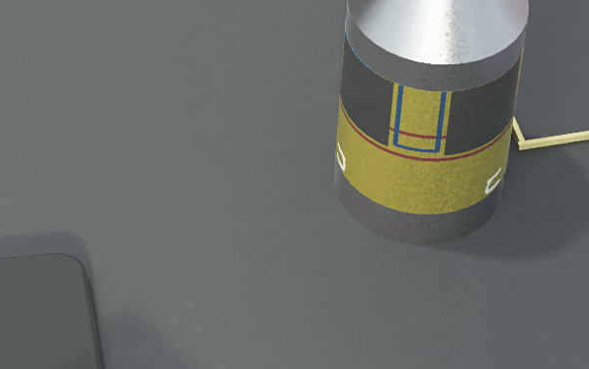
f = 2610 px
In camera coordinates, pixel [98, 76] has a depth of 94.6 cm.
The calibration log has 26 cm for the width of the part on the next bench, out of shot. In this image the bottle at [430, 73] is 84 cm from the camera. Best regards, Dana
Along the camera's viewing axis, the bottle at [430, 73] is 84 cm out.
